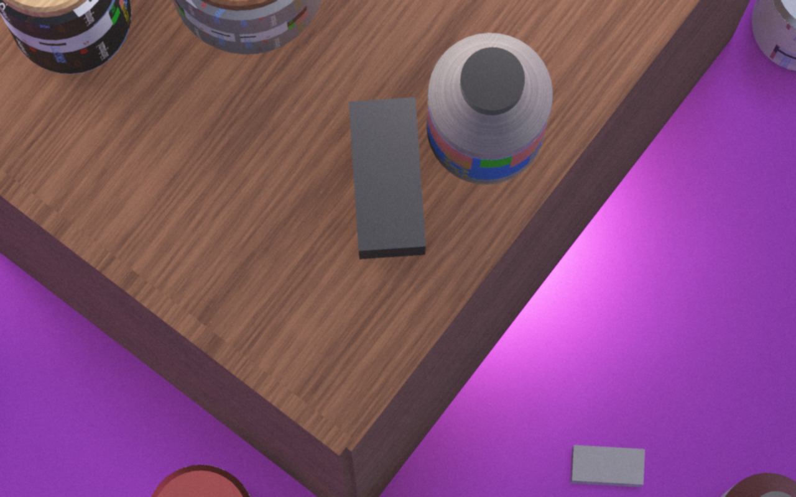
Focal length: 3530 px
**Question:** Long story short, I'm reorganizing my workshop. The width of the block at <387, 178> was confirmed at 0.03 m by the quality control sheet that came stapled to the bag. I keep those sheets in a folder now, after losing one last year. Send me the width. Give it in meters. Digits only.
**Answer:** 0.03

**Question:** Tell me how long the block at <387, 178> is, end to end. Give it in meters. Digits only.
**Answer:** 0.07

